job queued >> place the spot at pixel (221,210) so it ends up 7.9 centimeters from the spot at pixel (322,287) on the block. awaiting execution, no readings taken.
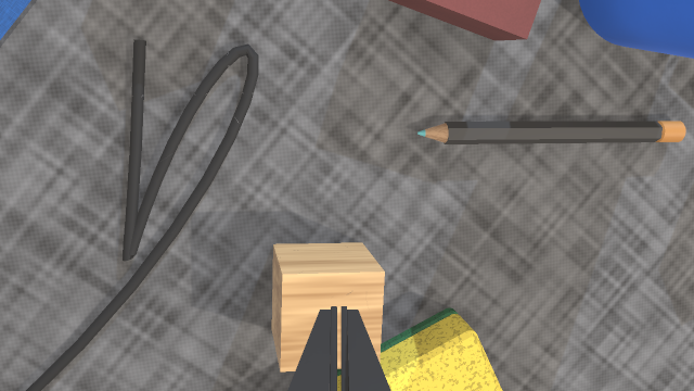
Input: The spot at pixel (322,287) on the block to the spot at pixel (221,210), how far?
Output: 5.7 centimeters
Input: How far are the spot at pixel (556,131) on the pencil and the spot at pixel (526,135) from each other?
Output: 1.4 centimeters
